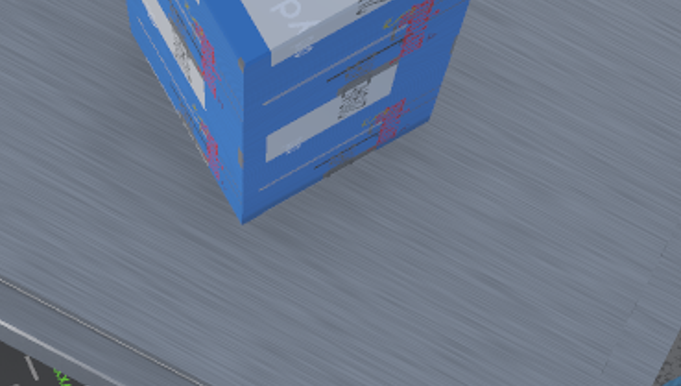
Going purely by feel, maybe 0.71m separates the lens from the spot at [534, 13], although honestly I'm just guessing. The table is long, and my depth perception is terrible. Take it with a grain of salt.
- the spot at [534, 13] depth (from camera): 0.84m
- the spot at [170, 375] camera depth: 0.84m
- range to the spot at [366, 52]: 0.68m
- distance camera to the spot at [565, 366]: 0.82m
